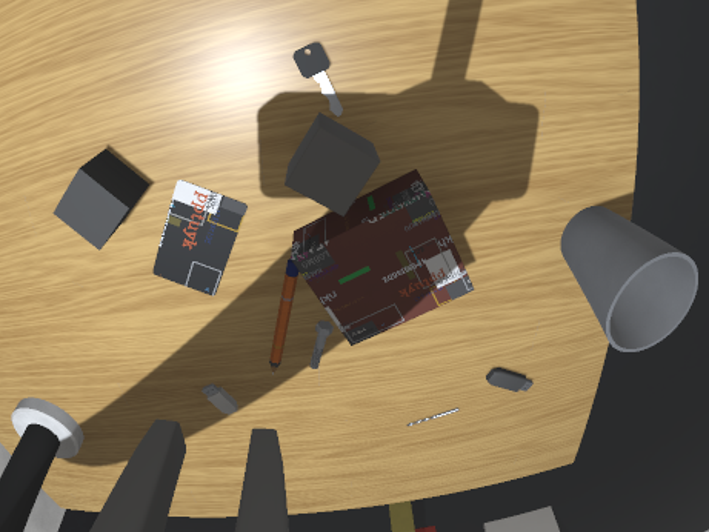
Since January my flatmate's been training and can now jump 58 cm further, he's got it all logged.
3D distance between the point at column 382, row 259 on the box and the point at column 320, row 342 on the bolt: 10.9 cm
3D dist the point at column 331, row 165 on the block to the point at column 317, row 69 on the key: 6.5 cm
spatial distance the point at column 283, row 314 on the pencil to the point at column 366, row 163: 14.8 cm
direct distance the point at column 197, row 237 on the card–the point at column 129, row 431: 26.7 cm
